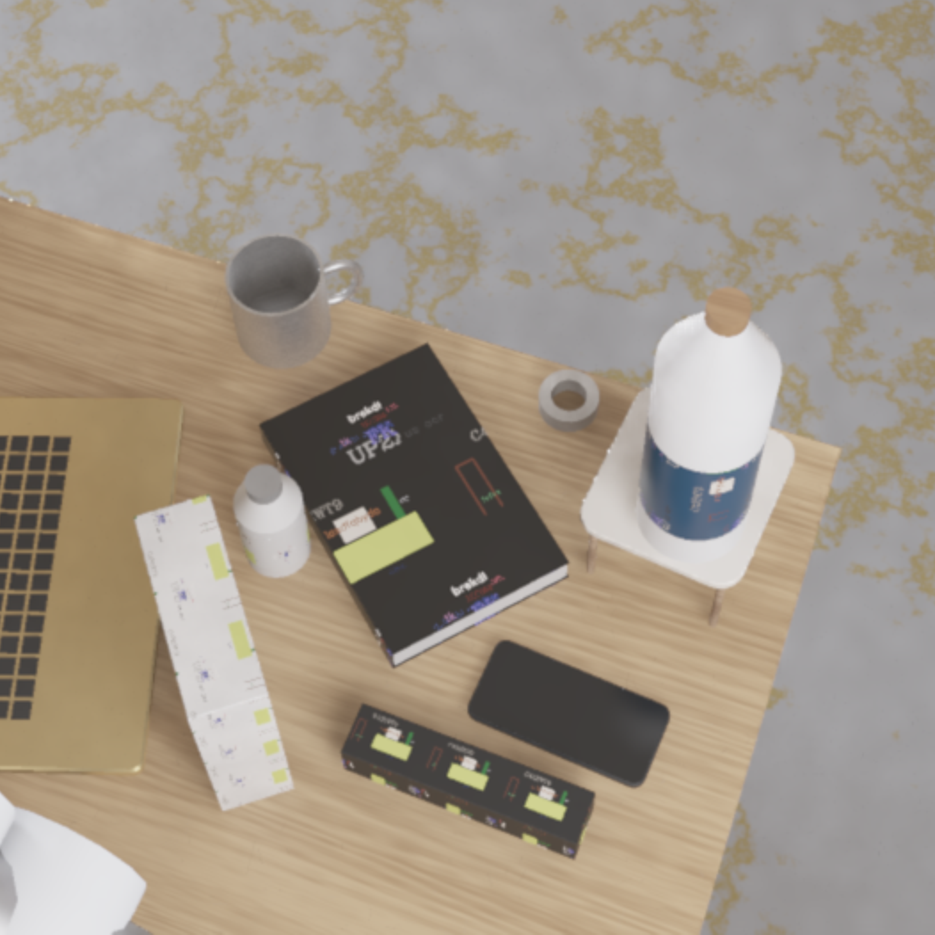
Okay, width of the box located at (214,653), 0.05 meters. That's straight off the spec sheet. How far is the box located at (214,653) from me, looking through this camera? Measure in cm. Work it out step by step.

Physical span = 5.0 cm (given)
Opposite edges: (174, 664), (251, 642)
Span in pixels = √((251 − 174)² + (664 − 642)²) = 80 px
Focal length ≈ 1950 px
Depth = focal length × physical span / span in pixels = 1950 × 5.0 / 80 = 121.9 cm
